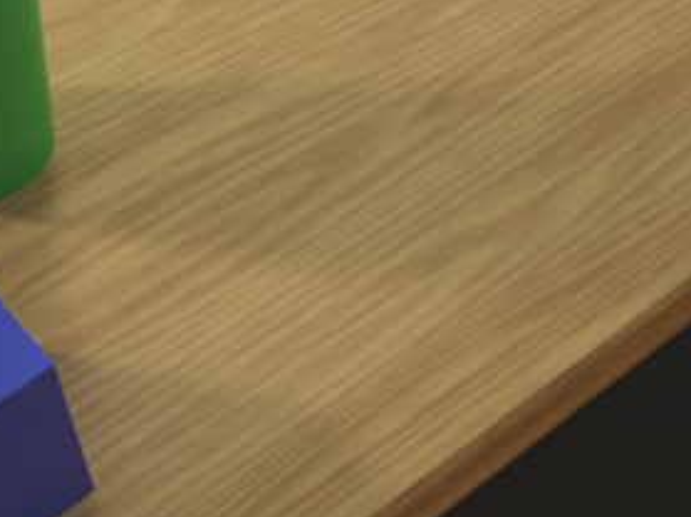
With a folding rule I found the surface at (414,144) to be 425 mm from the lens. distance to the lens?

The depth is 425 mm.

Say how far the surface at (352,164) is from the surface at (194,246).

71 mm

